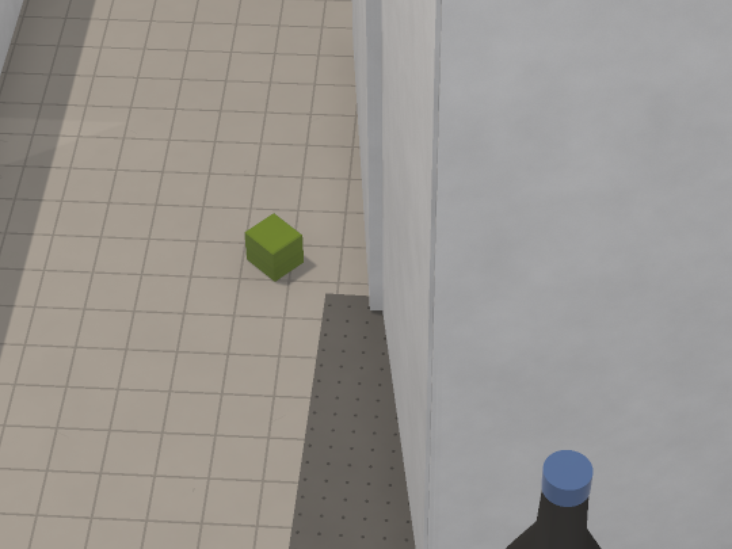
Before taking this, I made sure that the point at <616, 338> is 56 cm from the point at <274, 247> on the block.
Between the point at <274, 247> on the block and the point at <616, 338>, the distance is 56 cm.
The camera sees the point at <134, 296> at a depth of 185.8 cm.
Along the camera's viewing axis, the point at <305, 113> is 204.5 cm out.
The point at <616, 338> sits 136.4 cm from the camera.
